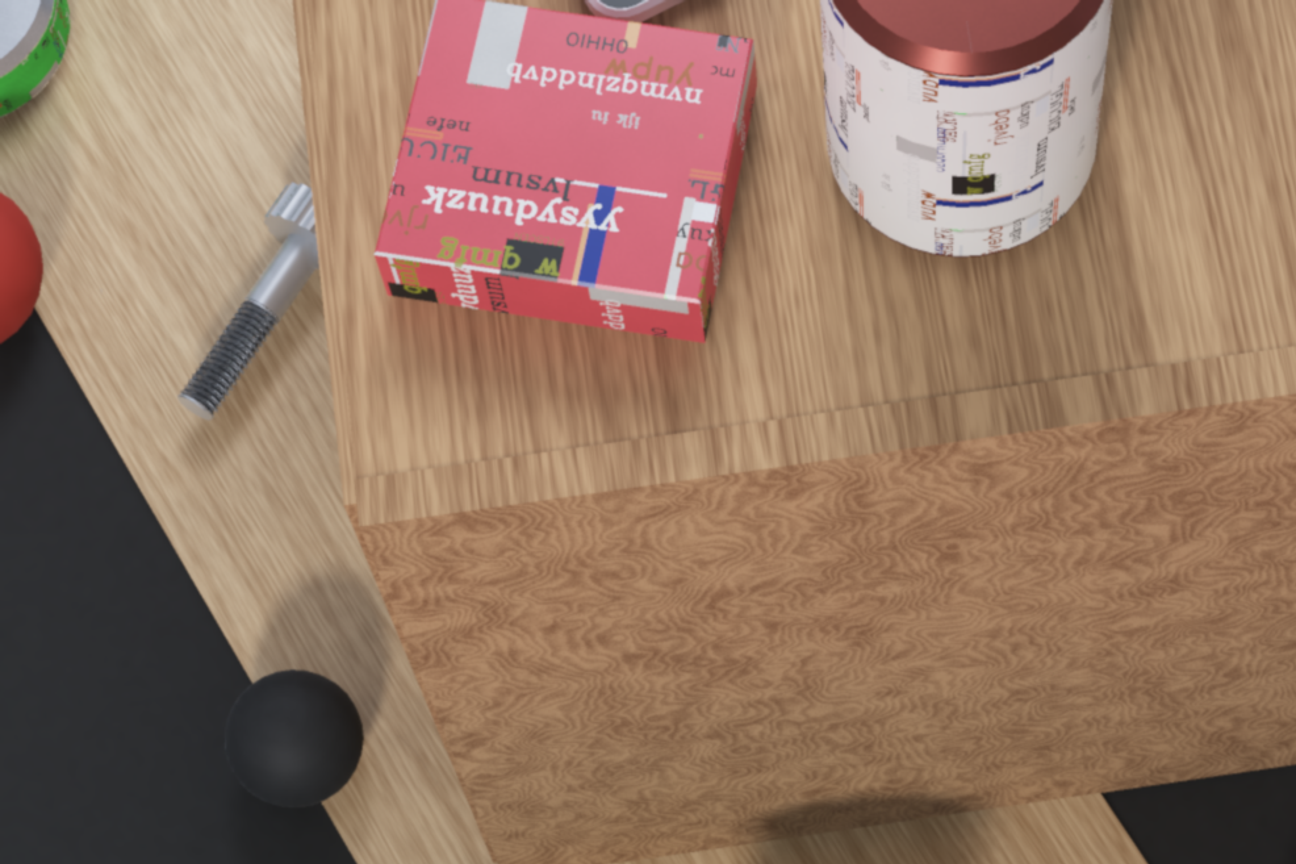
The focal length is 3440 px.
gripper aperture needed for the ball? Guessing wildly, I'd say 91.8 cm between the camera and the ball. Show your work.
Distance: about 122.3 cm
Edges: (225, 738), (363, 738)
Span in the image = 363 - 225 = 138 px
Actual span = distance * span in the image / focal length = 122.3 * 138 / 3440 = 4.9 cm
